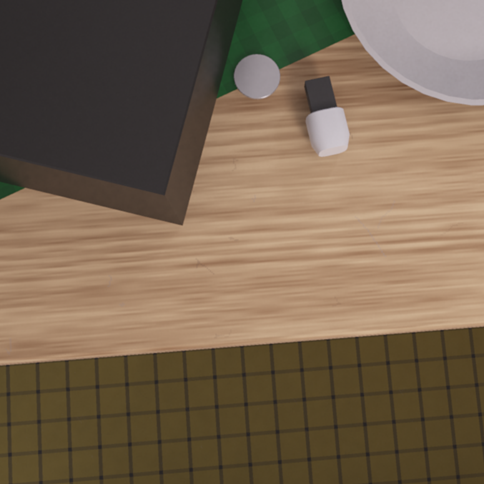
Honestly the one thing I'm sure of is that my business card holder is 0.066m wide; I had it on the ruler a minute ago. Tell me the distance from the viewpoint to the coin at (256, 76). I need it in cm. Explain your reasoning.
Physical span ≈ 2.4 cm
Opposite edges: (233, 76), (280, 76)
Span in the image = 280 − 233 = 47 px
Focal length ≈ 760 px
Distance from the camera = focal length × physical span ÷ span in the image = 760 × 2.4 ÷ 47 = 38.8 cm
